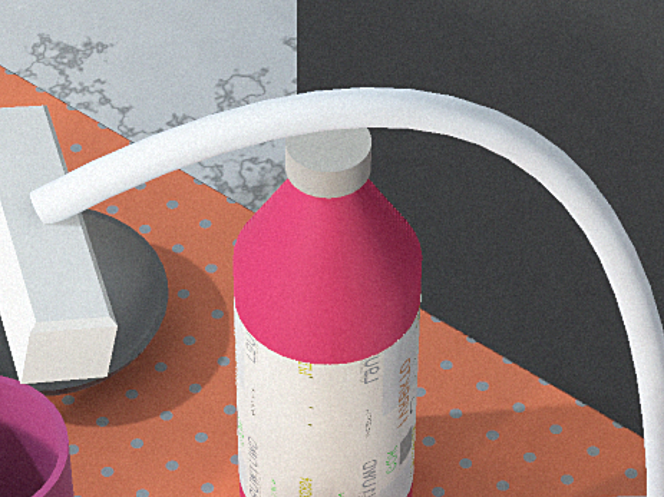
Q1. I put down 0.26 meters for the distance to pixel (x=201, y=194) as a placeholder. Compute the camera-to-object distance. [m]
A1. 1.305

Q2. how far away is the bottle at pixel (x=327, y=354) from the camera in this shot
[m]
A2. 1.081

